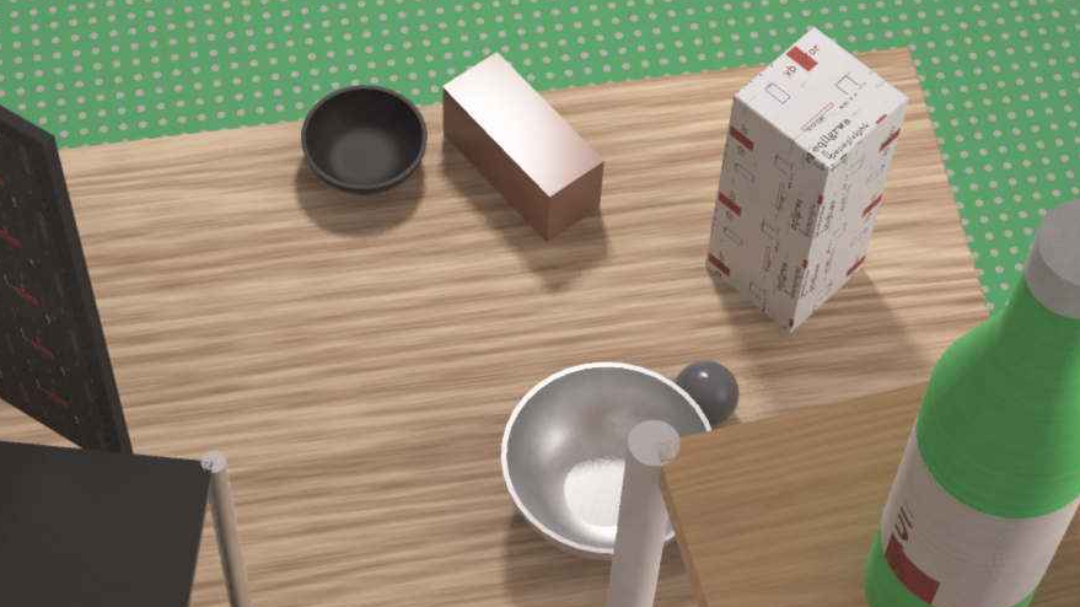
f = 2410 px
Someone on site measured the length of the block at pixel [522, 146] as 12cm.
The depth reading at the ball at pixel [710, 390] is 144.2cm.
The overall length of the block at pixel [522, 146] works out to 12cm.
